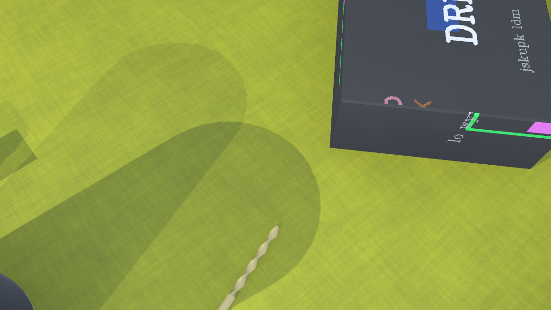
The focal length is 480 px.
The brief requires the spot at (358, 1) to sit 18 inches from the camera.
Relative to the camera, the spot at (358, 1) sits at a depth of 8 inches.
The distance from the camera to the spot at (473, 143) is 8 inches.
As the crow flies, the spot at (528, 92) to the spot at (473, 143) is 1 inch.
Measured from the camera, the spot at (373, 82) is 7 inches away.
